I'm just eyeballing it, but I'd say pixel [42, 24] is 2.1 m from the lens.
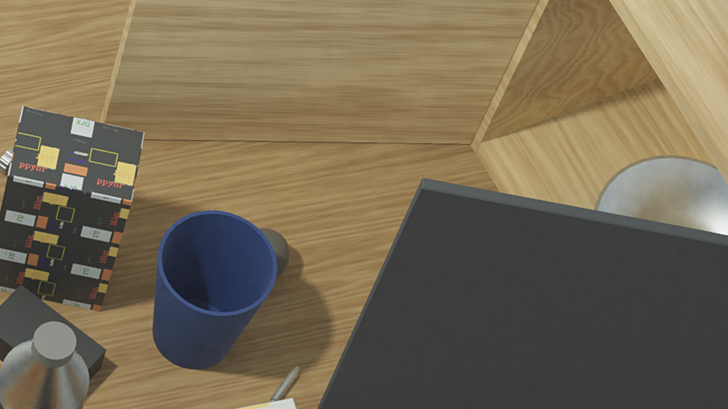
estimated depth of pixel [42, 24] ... 2.32 m
